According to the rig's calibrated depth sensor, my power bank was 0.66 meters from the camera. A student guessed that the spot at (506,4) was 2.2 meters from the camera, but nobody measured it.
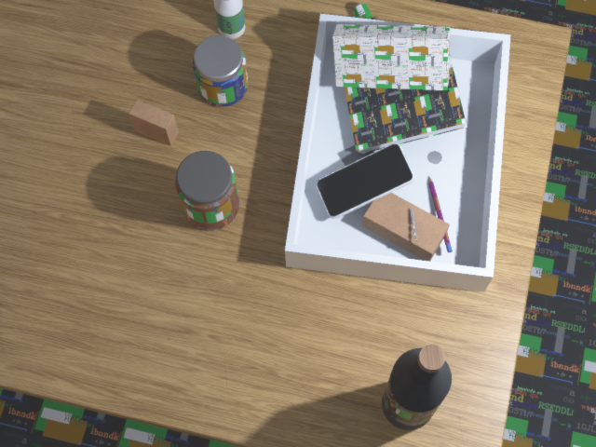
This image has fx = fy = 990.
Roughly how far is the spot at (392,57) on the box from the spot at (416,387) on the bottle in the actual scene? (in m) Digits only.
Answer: 0.53
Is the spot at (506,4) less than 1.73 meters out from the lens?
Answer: No.
